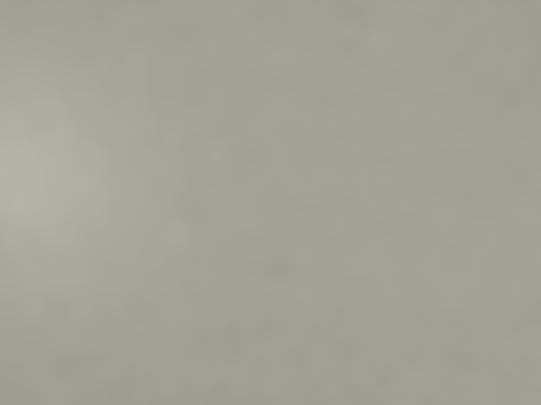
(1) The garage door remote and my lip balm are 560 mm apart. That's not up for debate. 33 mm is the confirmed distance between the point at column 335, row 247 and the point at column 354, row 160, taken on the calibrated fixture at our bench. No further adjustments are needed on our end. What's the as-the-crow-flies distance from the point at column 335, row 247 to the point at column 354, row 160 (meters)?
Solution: 0.033 meters.
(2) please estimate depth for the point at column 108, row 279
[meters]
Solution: ~0.205 meters.
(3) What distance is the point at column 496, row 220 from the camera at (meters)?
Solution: ~0.224 meters.
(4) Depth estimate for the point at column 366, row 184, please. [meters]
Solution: ~0.223 meters.
